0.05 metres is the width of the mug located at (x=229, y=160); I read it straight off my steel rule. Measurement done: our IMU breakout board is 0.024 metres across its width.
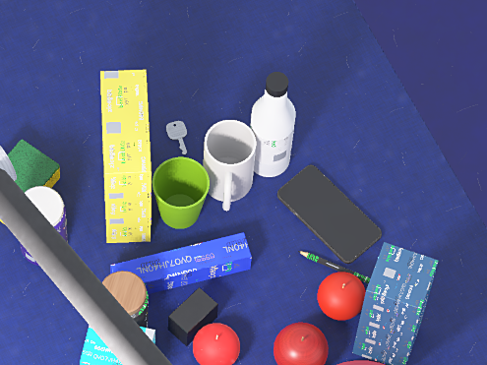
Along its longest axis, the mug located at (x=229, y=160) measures 0.09 metres.
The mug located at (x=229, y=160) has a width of 0.05 metres.
